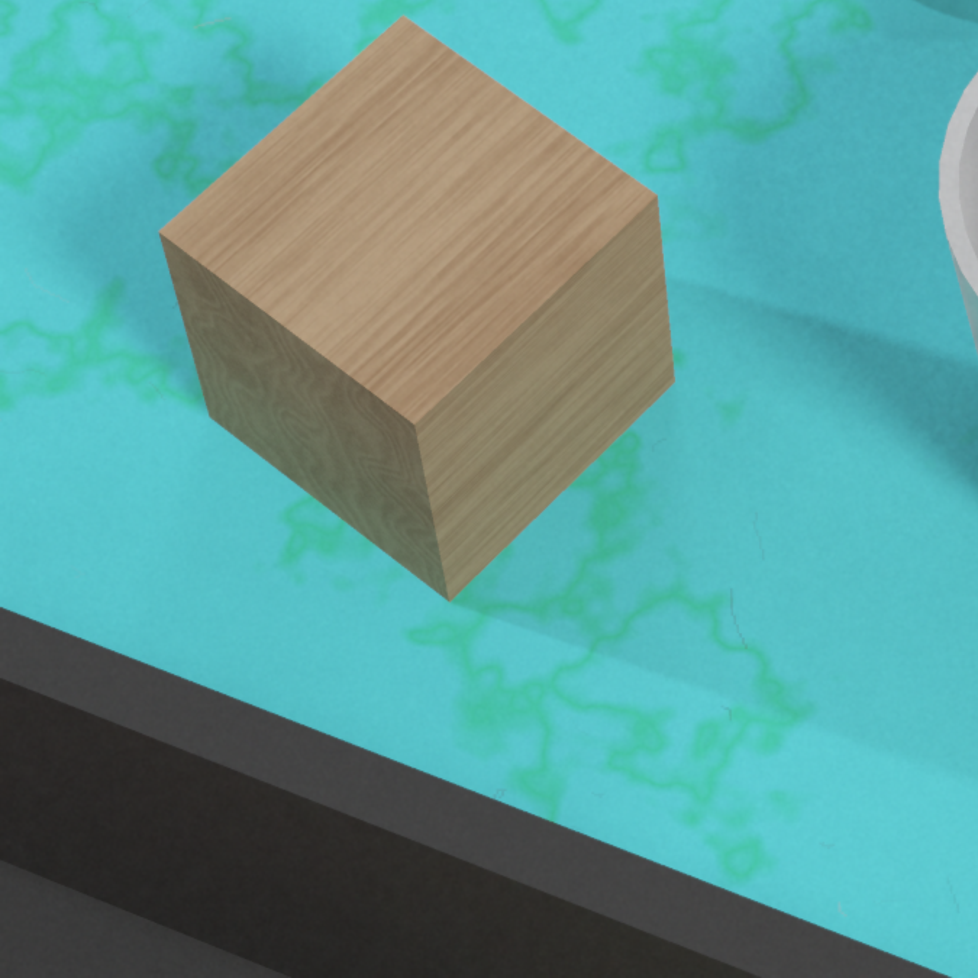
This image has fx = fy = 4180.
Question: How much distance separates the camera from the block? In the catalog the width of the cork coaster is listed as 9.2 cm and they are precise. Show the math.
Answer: Real size ≈ 7.8 cm
Endpoints: (266, 135), (589, 465)
Apparent size = √((589 − 266)² + (465 − 135)²) = 462 px
Distance from the camera = focal length × real size / apparent size = 4180 × 7.8 / 462 = 70.6 cm
